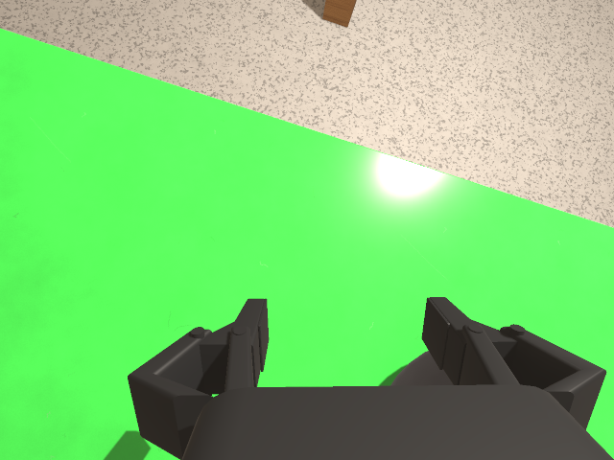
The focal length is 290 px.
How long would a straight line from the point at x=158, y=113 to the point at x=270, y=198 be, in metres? Close to 0.139 m.
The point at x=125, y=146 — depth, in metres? Its depth is about 0.278 m.
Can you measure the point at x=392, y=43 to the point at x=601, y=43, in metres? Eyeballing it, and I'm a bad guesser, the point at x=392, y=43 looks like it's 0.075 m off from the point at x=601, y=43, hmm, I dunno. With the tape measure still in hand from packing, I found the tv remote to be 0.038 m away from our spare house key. It comes to 1.065 m.
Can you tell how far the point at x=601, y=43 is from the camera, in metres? Roughly 1.433 m from the viewpoint.
